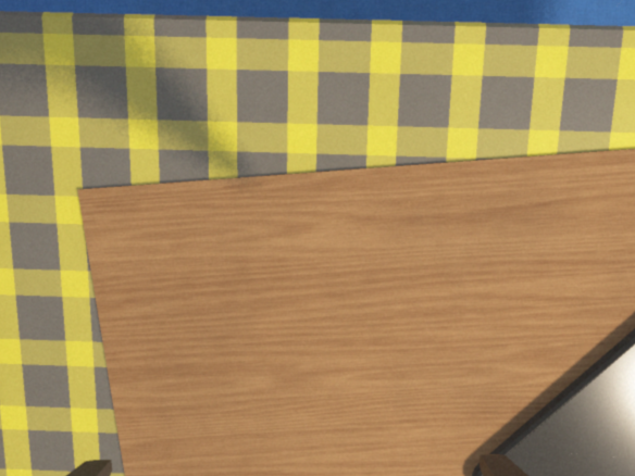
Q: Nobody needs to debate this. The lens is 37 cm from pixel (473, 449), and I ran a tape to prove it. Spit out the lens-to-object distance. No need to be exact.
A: 37 cm
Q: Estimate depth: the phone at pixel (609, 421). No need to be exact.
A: ~35 cm
